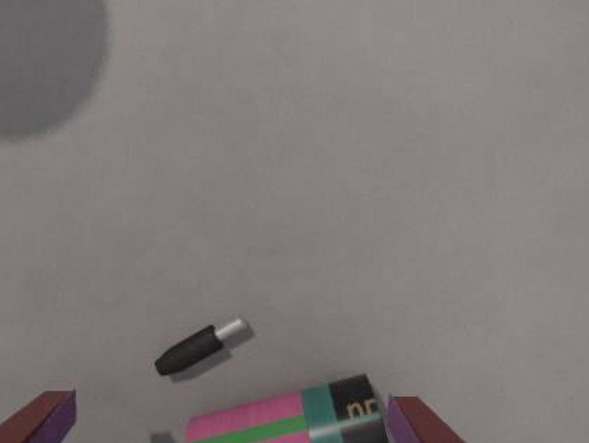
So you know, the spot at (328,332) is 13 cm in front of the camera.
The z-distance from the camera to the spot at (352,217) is 12.8 cm.
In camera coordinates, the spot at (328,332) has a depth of 13 cm.
